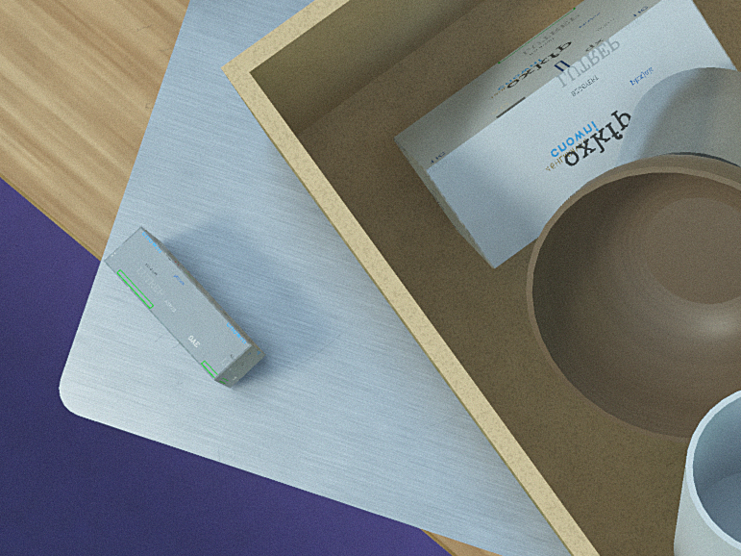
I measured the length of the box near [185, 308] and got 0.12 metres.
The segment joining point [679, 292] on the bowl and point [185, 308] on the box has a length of 0.32 metres.
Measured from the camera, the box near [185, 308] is 1.78 metres away.
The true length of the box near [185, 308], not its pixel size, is 0.12 metres.
